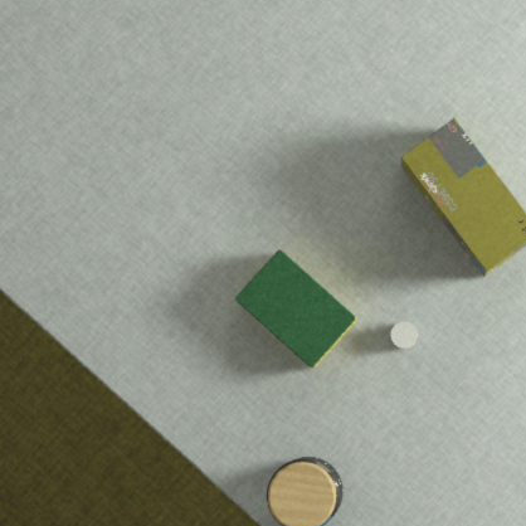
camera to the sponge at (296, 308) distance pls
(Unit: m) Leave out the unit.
1.69
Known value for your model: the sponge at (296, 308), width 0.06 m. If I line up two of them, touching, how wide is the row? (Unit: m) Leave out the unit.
0.12
